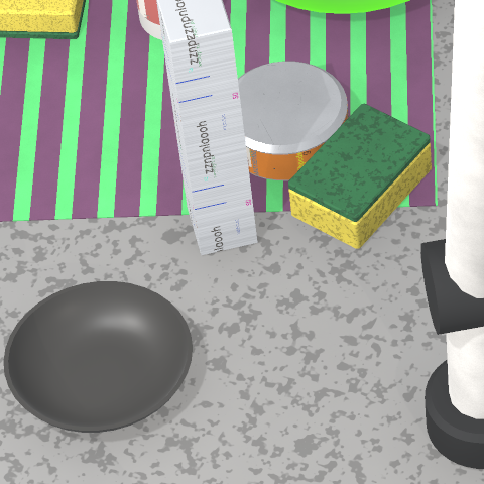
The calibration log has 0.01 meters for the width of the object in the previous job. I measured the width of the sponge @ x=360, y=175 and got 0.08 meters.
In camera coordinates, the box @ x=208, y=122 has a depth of 2.26 meters.
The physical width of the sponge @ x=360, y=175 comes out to 0.08 meters.
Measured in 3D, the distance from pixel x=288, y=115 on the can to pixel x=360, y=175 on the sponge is 0.09 meters.
